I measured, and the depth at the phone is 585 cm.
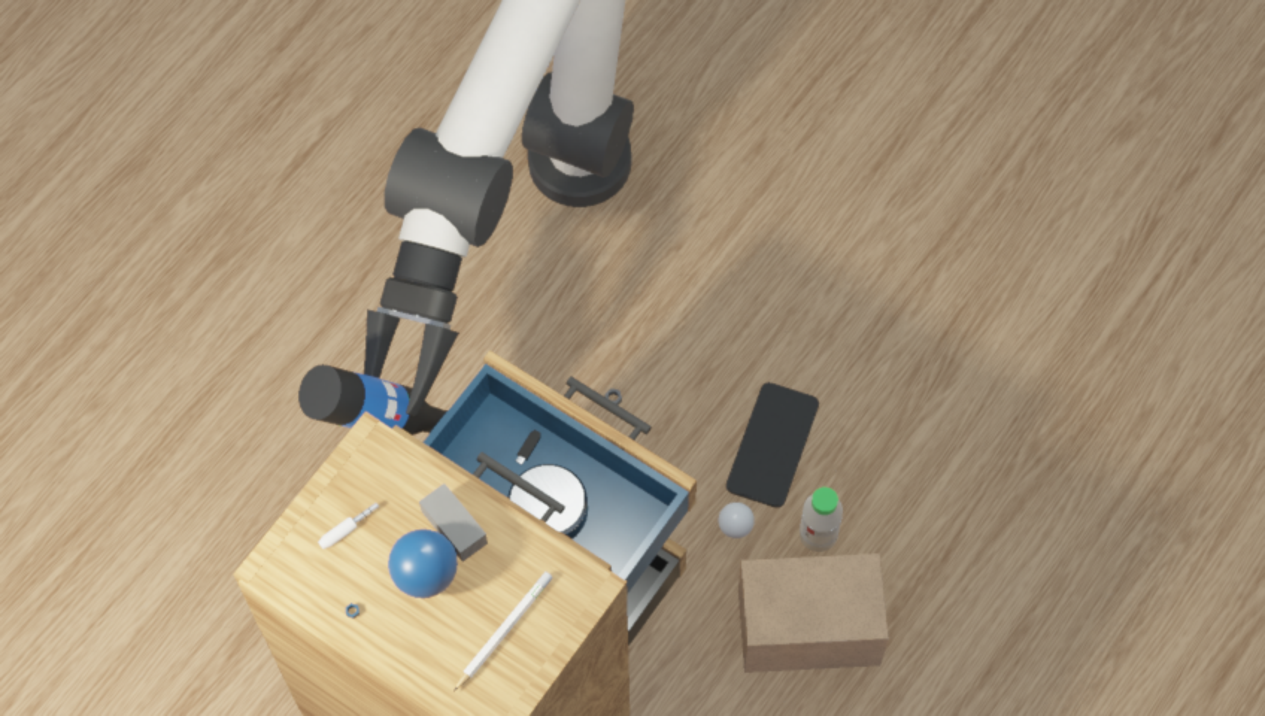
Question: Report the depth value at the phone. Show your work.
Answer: Distance = 585.0 cm (from the question)
There's nothing to calculate: the depth is 585.0 cm.
